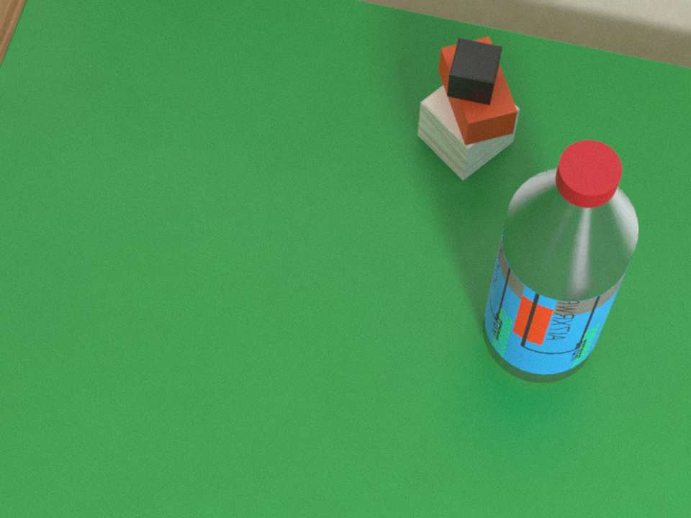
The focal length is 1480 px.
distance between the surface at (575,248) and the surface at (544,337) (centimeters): 9
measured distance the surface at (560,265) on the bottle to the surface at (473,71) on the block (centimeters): 16
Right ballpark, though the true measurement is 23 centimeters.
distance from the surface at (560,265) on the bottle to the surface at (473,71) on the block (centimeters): 23
